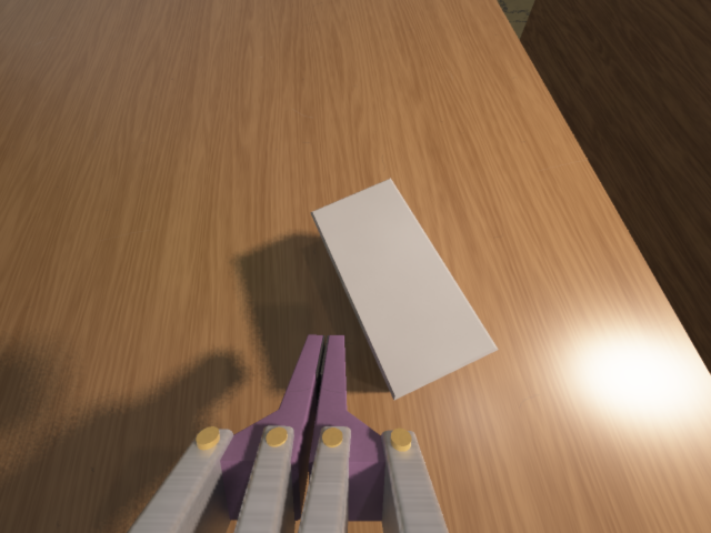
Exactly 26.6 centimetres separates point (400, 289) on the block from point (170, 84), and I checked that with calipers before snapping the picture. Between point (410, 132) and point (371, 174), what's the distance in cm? roughly 4.2 centimetres
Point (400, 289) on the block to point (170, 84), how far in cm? 26.6 centimetres
